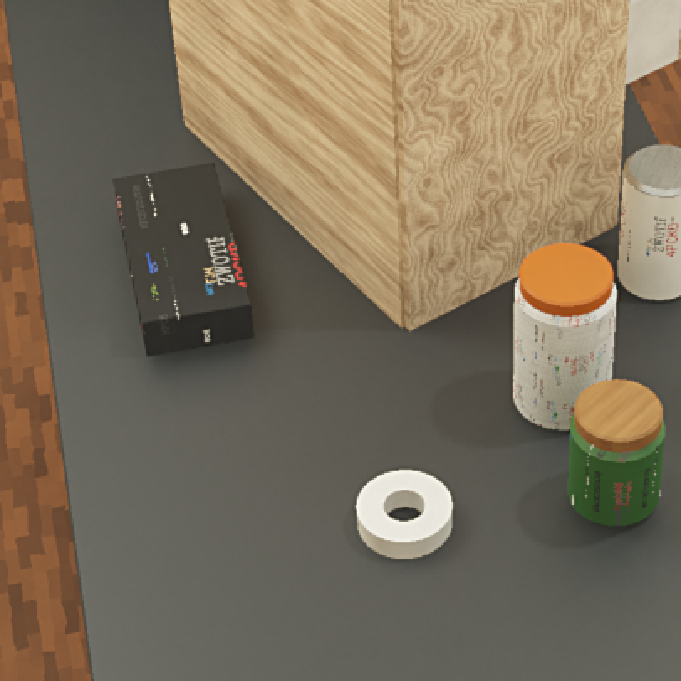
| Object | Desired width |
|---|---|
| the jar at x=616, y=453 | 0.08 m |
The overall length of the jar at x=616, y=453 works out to 0.11 m.
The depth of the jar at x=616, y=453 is 1.51 m.
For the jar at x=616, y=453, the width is 0.07 m.
